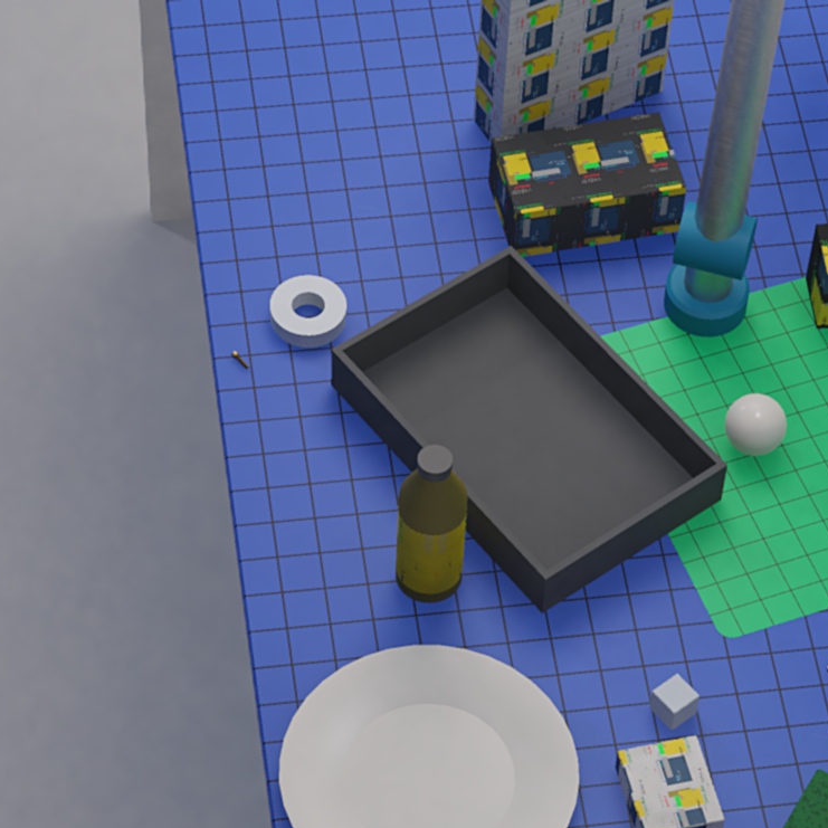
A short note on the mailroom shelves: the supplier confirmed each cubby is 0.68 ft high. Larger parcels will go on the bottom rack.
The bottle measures 0.2 ft across.
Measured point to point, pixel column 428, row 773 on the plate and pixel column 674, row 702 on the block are 0.7 ft apart.
